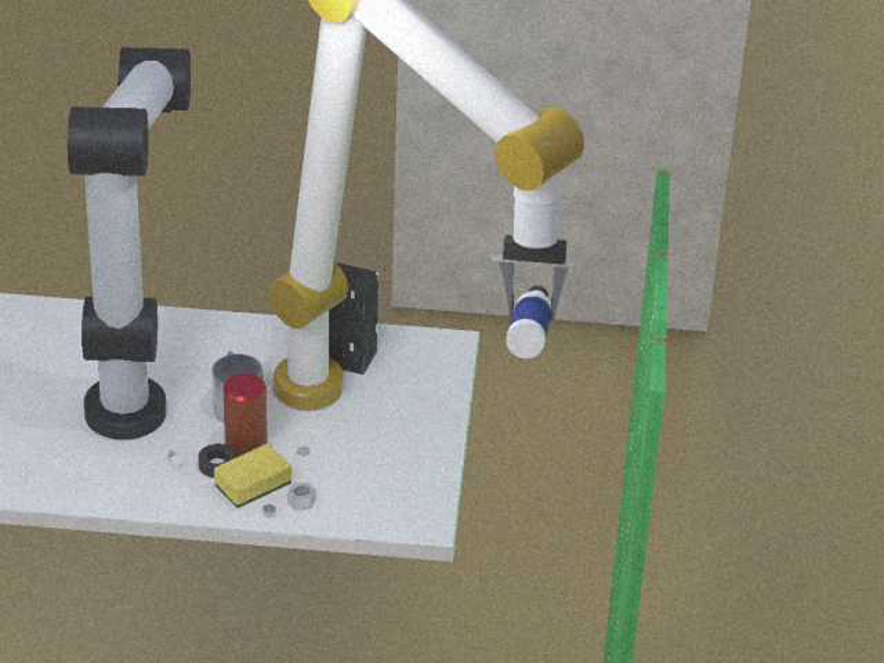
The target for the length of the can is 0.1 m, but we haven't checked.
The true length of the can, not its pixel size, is 0.12 m.
